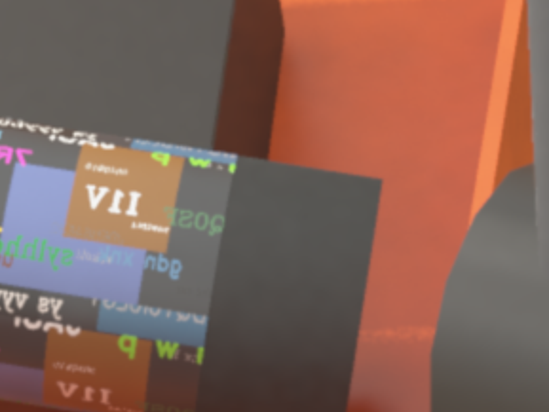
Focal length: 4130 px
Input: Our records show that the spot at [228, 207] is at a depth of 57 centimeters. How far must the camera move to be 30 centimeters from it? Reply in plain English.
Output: It works out to 27 centimeters.
